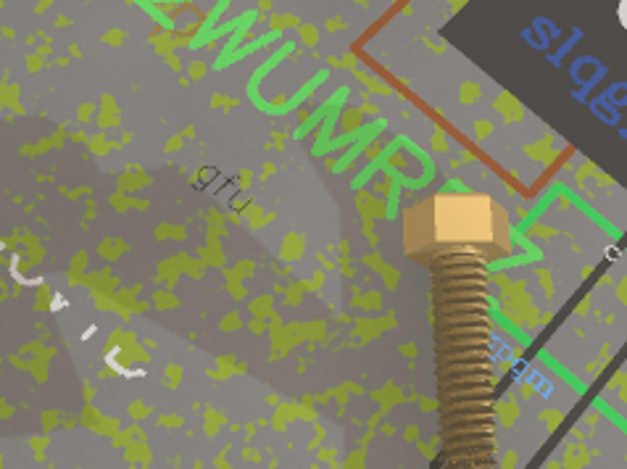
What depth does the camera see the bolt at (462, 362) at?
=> The bolt at (462, 362) sits about 5.4 inches away.
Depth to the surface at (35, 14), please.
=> About 6.7 inches.
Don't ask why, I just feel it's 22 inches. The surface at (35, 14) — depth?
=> The depth is 6.7 inches.
